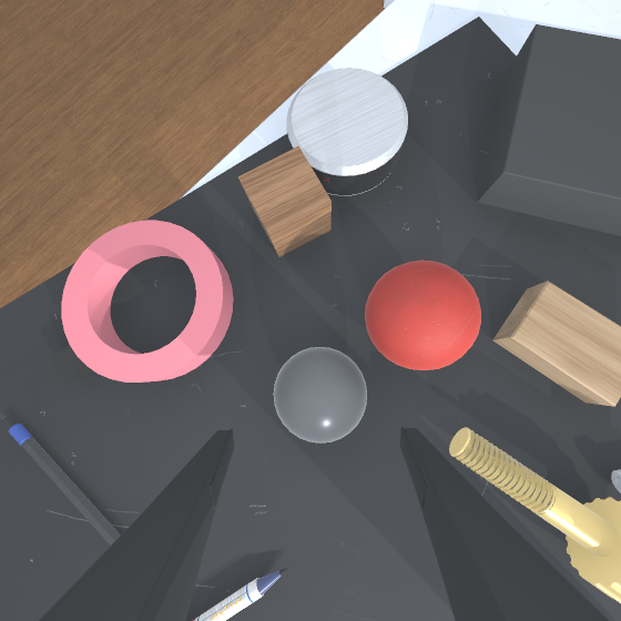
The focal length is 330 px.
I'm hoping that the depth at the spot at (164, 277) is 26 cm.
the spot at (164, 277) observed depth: 25 cm
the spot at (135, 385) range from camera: 23.7 cm
